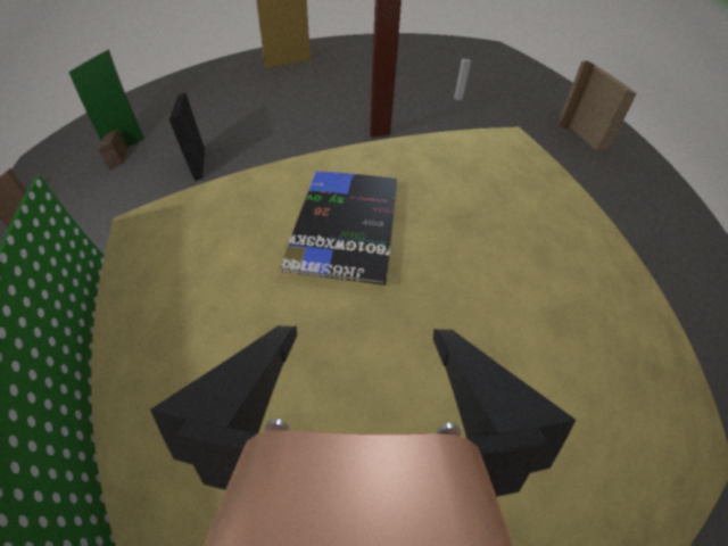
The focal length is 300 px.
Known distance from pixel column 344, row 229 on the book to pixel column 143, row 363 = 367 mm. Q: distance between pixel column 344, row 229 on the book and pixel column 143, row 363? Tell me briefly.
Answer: I'll go with the given 367 mm.
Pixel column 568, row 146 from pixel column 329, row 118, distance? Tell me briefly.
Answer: It comes to 2270 mm.
